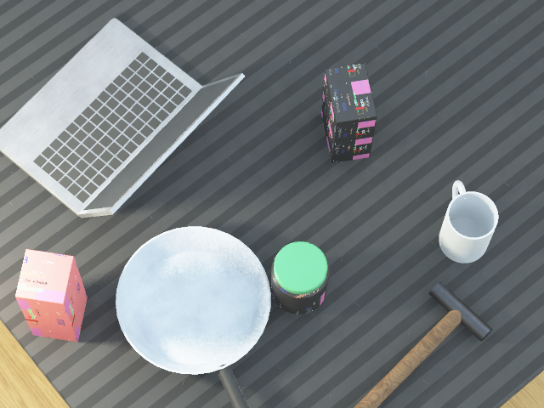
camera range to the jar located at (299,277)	230 centimetres
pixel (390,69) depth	255 centimetres
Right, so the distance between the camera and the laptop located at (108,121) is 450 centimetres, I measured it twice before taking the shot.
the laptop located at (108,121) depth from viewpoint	450 centimetres
